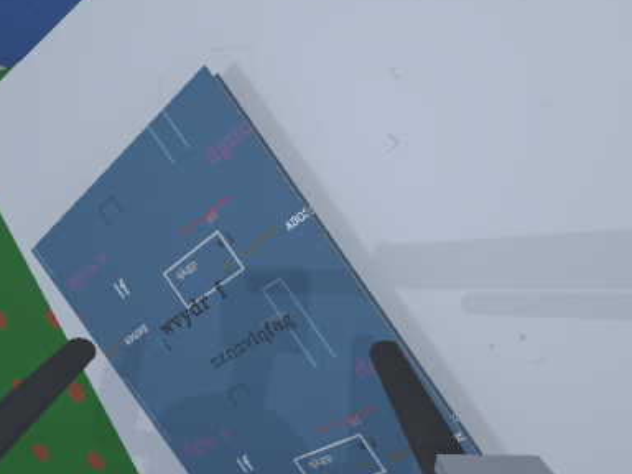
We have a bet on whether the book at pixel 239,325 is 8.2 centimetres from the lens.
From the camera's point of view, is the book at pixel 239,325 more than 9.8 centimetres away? Yes.
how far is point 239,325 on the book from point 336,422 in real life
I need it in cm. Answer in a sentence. It's about 6.6 centimetres.
